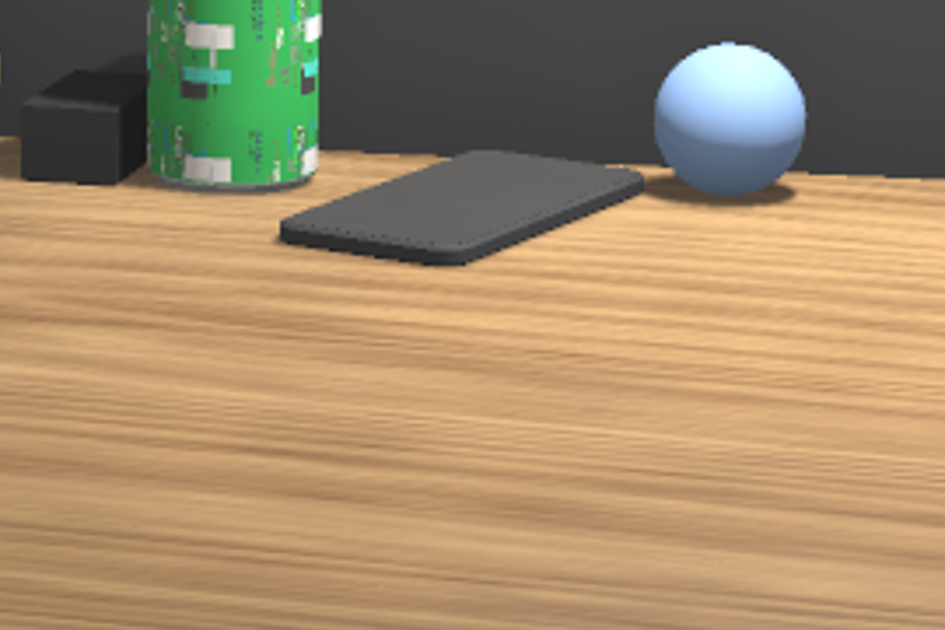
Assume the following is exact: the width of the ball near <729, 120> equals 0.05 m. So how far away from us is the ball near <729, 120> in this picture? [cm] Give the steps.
Actual size ≈ 5.0 cm (your figure)
Edge pixels: (656, 120), (803, 120)
Size in the image = 803 - 656 = 147 px
Focal length ≈ 4470 px
Distance = focal length · actual size / size in the image = 4470 · 5.0 / 147 = 152.0 cm
